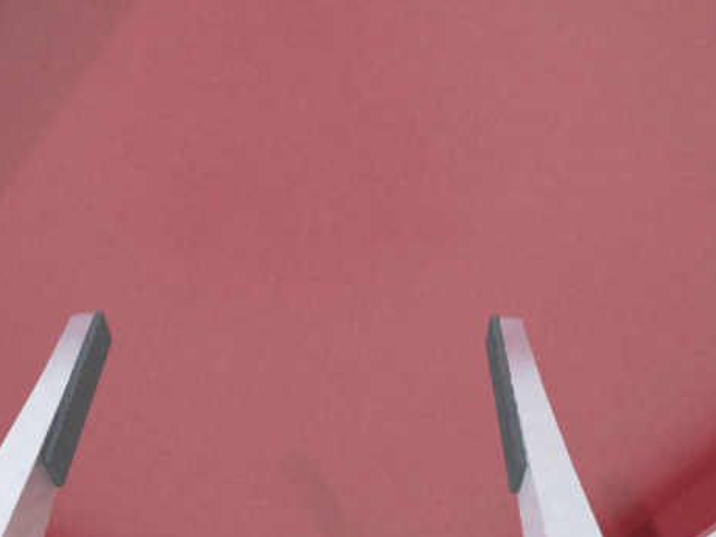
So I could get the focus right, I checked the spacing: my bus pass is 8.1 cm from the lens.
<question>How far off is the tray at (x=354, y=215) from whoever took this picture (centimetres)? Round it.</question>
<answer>Approx. 15 cm</answer>
